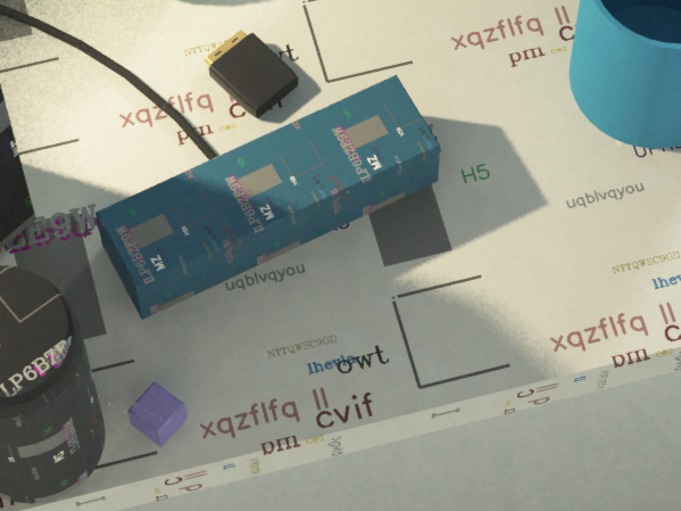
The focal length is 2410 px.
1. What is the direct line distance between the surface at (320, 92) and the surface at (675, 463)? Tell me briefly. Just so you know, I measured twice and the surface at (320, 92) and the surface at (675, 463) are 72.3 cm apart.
No need to estimate: it's 72.3 cm.
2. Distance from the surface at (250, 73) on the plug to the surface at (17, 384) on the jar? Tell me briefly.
30.7 cm
